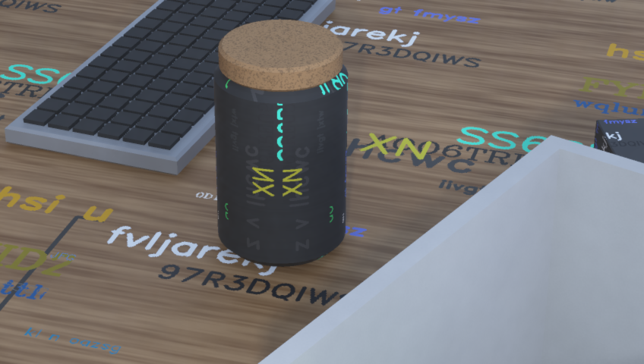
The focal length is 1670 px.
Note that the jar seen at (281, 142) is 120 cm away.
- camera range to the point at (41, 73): 155.4 cm
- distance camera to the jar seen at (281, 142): 120 cm
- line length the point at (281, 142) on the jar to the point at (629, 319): 31.5 cm
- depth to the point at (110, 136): 140.2 cm
